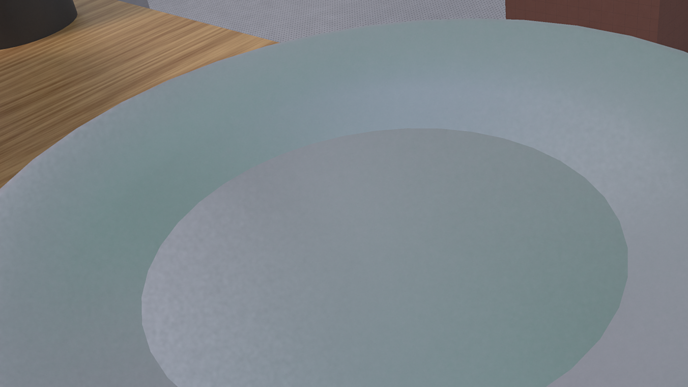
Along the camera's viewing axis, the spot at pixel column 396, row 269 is 188 mm out.
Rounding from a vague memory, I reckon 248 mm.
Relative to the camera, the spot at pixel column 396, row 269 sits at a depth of 188 mm.
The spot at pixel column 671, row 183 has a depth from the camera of 191 mm.
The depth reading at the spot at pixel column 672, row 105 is 210 mm.
